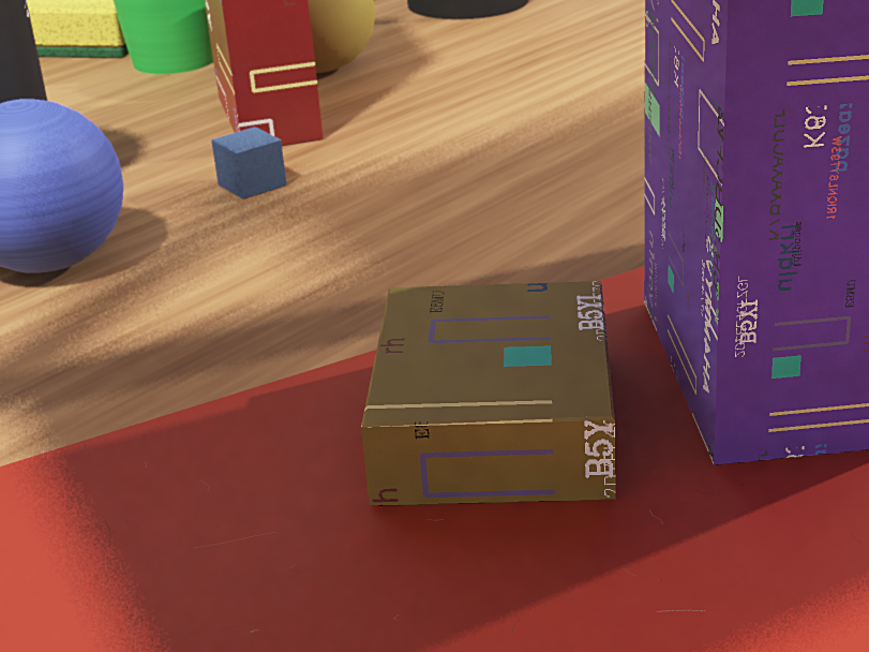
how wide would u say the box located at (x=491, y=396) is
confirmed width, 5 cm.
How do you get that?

Physical size = 5.0 cm (as stated)
So the width is 5.0 cm.
